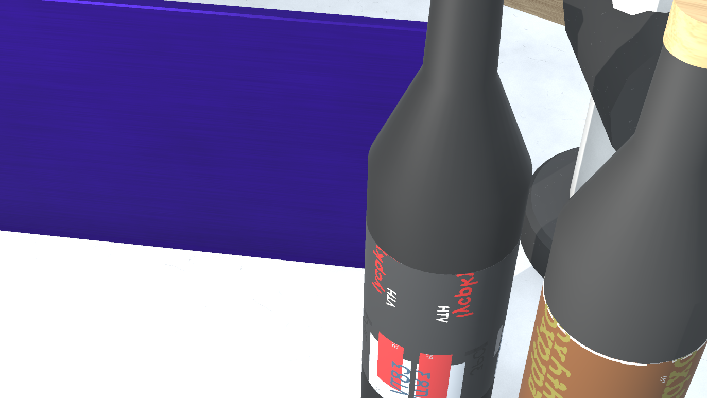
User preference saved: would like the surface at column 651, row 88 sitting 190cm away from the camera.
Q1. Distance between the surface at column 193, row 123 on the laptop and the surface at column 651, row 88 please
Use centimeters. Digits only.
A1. 29

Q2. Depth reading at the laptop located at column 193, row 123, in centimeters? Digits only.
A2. 56

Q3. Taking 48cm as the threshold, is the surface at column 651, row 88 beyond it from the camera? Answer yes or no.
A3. No.

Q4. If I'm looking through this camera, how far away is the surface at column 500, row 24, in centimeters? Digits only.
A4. 39

